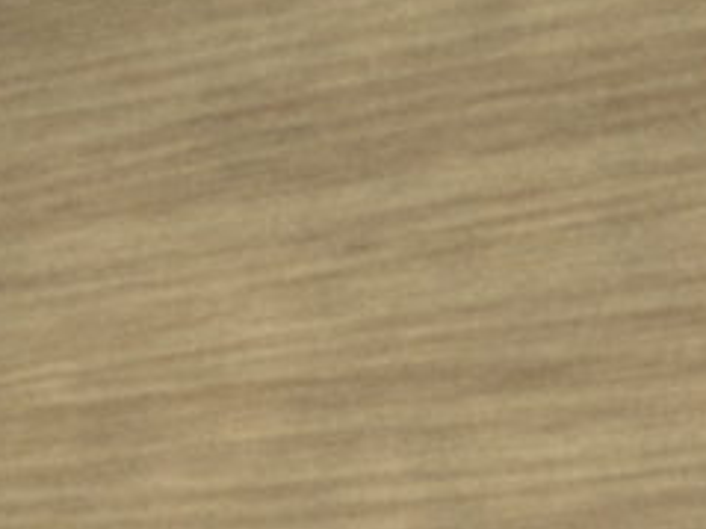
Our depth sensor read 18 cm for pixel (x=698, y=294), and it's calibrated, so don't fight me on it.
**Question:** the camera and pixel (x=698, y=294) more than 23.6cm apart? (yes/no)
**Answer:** no

